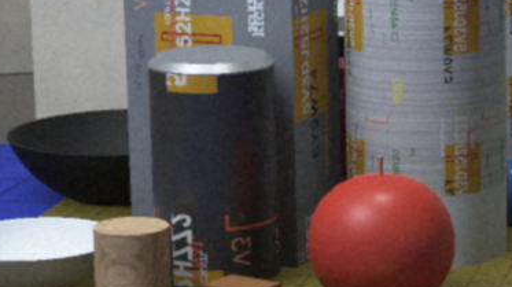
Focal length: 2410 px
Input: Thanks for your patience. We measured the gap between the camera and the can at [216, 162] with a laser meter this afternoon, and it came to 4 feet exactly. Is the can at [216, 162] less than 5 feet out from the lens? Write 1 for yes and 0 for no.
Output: 1
